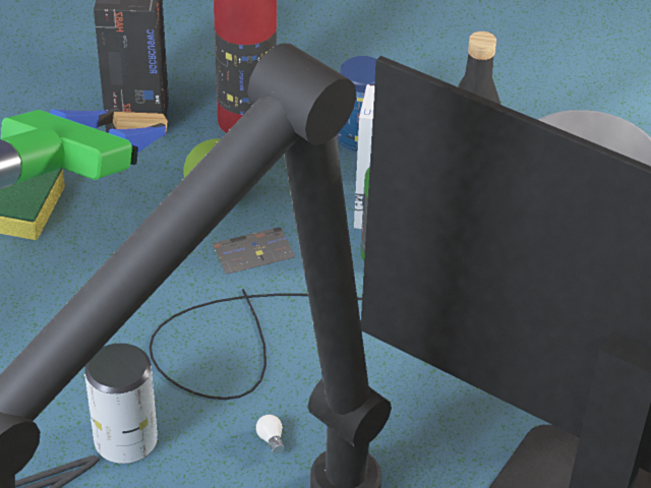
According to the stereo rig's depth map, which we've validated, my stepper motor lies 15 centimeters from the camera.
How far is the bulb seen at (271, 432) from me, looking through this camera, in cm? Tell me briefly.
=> Approximately 161 centimeters.
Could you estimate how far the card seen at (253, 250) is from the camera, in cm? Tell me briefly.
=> 183 centimeters.
